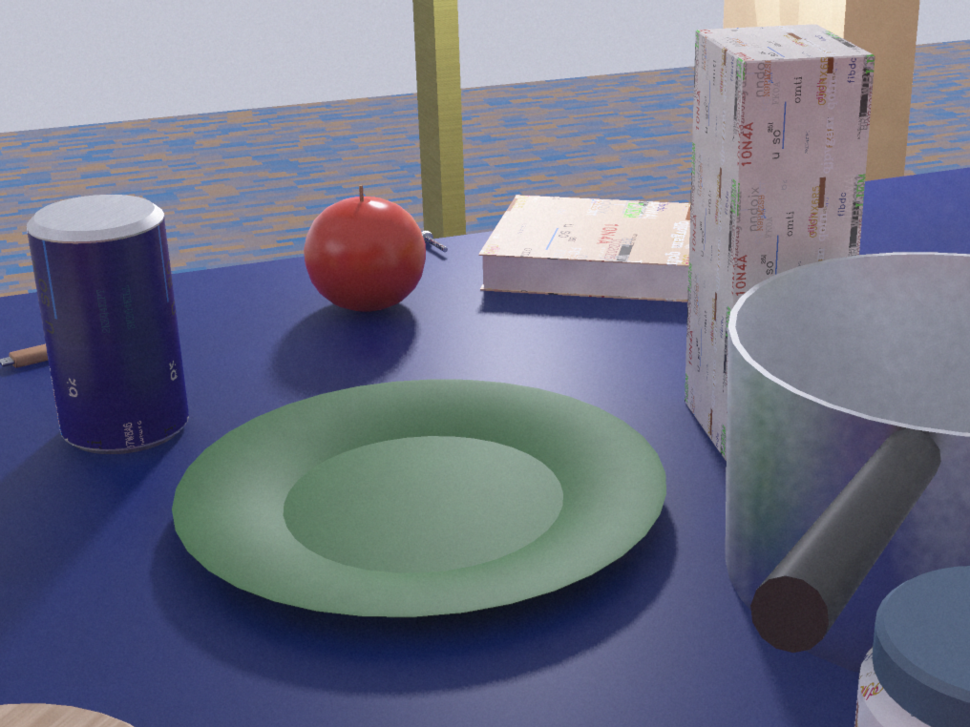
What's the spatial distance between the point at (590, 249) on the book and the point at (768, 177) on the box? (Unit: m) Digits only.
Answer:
0.292
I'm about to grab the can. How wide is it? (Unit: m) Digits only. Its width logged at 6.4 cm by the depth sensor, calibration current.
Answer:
0.064
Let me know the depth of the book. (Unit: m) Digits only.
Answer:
0.989
